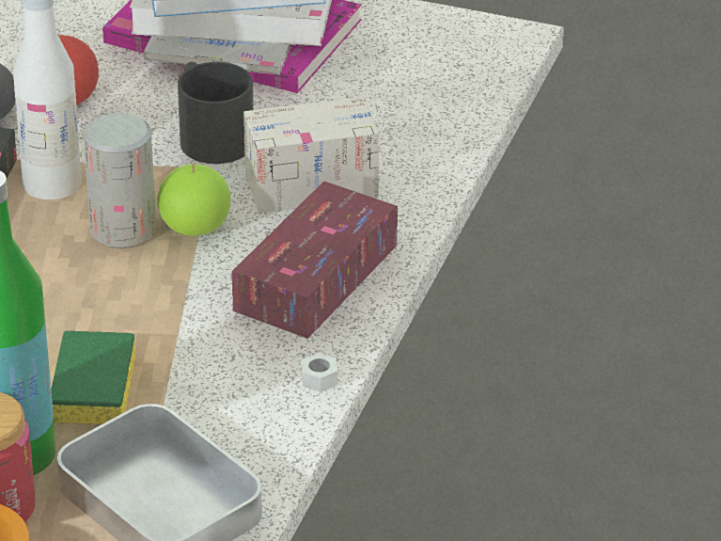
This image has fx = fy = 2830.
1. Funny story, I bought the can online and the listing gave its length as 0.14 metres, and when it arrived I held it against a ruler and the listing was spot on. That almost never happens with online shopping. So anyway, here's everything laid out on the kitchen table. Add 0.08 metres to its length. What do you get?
0.22 metres
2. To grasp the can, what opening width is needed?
about 0.07 metres
